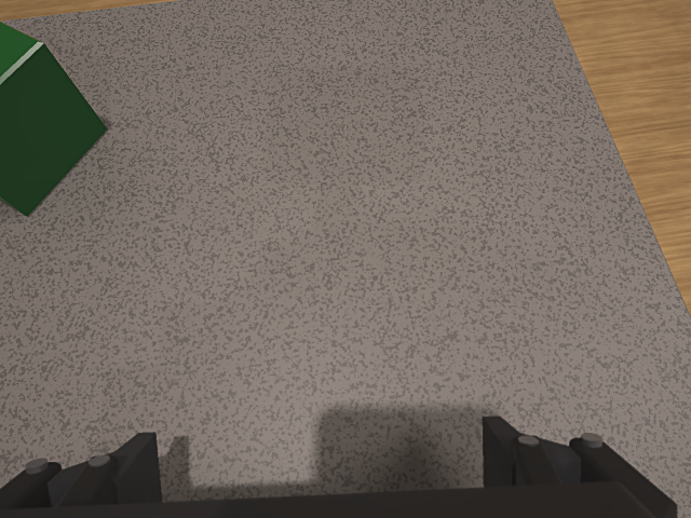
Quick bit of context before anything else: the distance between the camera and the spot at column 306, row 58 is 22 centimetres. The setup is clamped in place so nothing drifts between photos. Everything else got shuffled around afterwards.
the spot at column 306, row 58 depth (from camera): 22 centimetres
